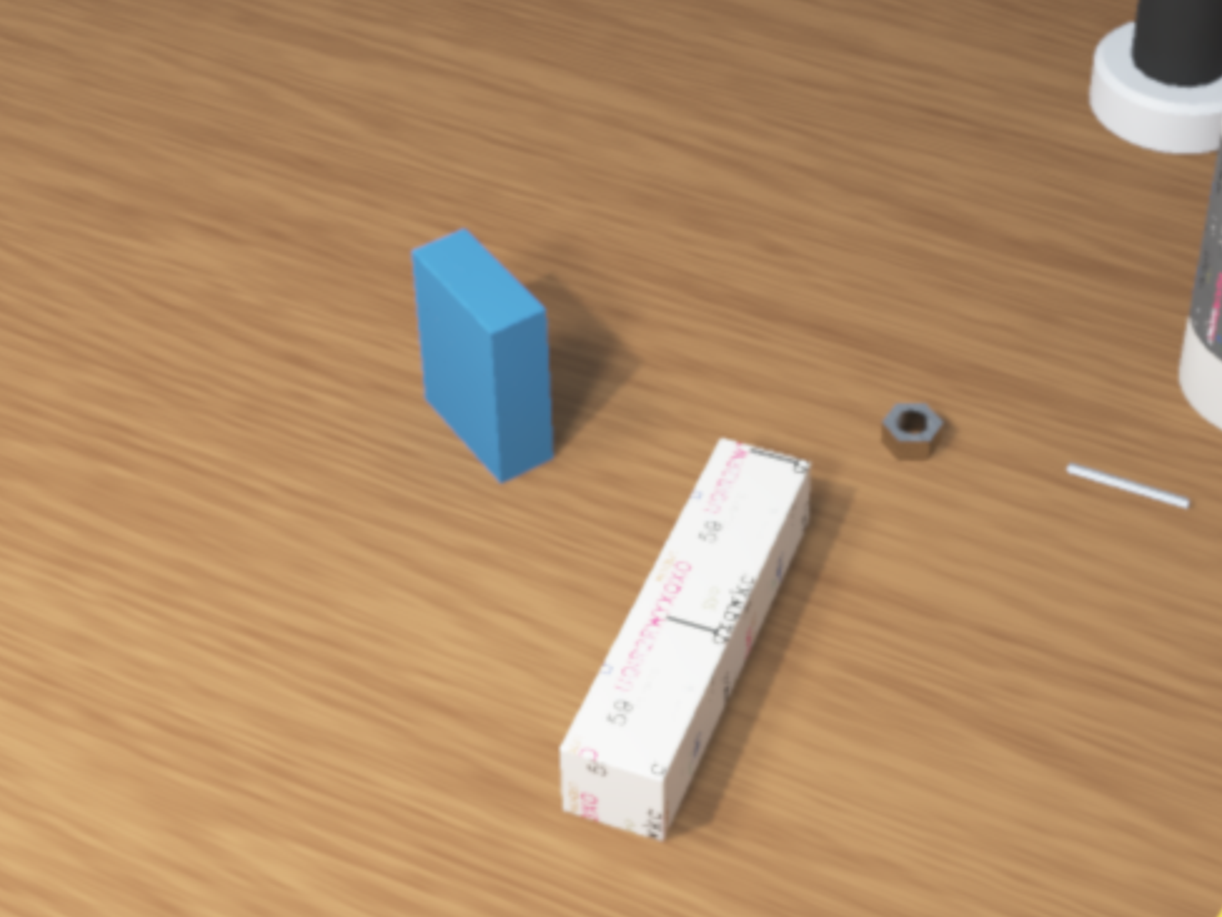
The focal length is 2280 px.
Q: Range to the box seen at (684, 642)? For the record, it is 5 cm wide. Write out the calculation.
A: True span = 5.0 cm (from the question)
Opposite edges: (632, 611), (741, 661)
Apparent span = √((741 − 632)² + (661 − 611)²) = 120 px
Depth = focal length × true span / apparent span = 2280 × 5.0 / 120 = 95.0 cm
